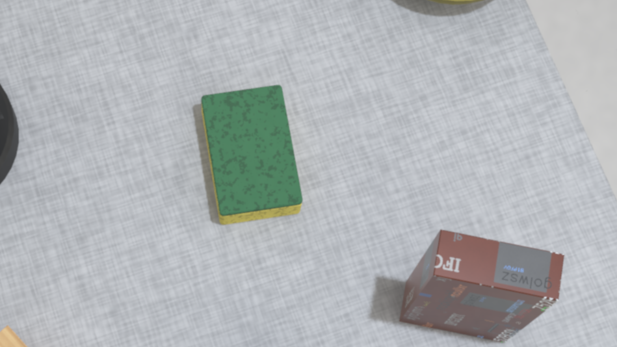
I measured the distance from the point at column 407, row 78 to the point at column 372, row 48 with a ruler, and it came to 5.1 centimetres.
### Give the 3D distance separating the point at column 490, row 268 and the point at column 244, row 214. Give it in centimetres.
28.4 centimetres

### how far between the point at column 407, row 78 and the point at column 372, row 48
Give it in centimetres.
It comes to 5.1 centimetres.

